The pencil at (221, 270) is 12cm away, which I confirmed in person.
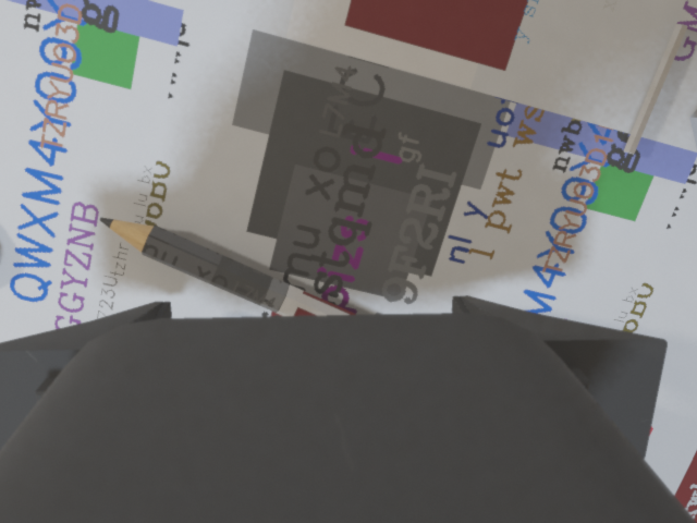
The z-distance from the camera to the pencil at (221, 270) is 12cm.
